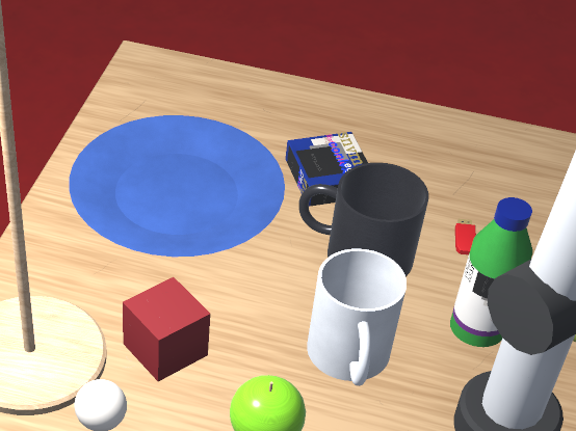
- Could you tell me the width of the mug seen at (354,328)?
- Probably around 7.5 cm.
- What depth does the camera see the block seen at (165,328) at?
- Estimated at 106.9 cm.
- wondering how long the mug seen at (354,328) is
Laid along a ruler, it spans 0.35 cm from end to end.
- Roughly 12 cm. The 0.35 cm figure must have the wrong number or unit.
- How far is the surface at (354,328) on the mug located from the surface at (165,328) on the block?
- About 16.7 cm, straight-line.
